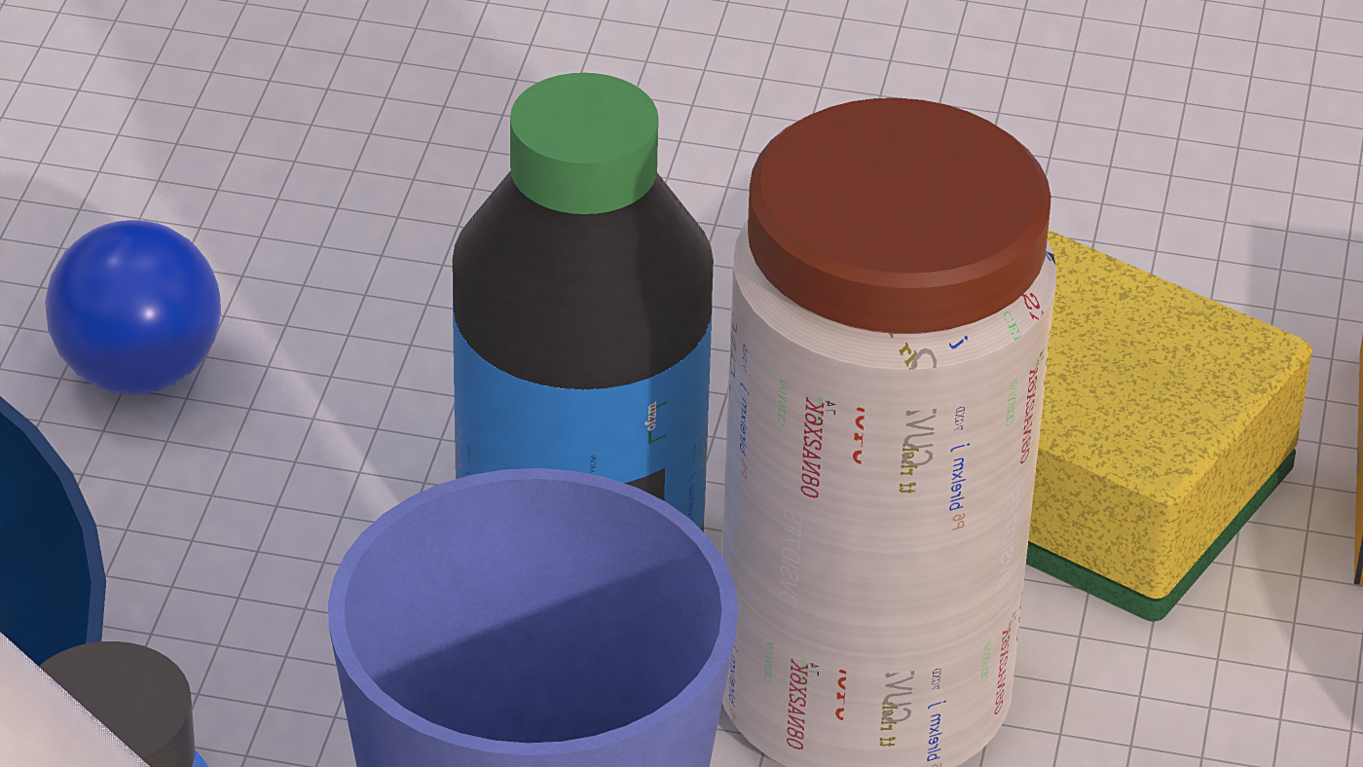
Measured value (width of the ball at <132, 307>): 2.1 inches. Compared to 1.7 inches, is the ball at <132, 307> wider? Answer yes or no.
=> Yes.
